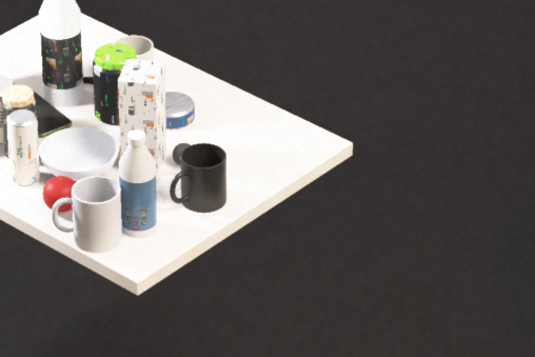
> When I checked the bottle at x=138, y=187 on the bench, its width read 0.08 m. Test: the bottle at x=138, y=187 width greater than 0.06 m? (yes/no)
yes
